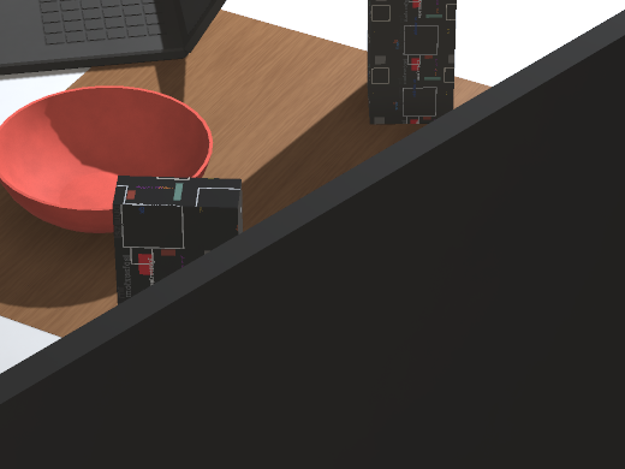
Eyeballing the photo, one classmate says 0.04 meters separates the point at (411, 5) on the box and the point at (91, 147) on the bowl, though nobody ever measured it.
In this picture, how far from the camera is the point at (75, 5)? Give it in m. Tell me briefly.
It's roughly 2.63 meters from the lens.
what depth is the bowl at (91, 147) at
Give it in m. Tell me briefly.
Roughly 2.43 meters from the viewpoint.
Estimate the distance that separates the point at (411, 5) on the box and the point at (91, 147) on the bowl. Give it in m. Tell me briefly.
Approximately 0.3 meters.
